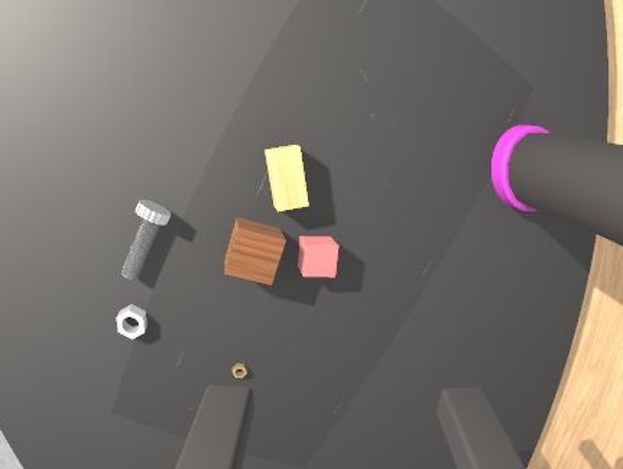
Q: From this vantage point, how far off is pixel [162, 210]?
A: about 30.4 cm
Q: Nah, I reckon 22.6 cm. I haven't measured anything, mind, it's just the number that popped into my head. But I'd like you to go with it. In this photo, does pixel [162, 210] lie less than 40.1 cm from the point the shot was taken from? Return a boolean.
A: true
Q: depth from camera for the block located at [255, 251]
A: about 30.3 cm
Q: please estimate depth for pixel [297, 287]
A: about 36 cm
